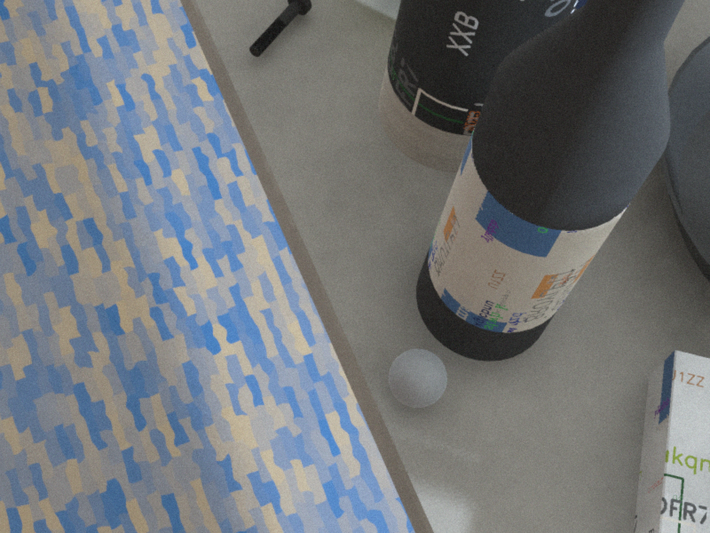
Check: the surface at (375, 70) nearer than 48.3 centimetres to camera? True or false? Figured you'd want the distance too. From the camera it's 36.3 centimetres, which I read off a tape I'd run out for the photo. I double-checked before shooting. true
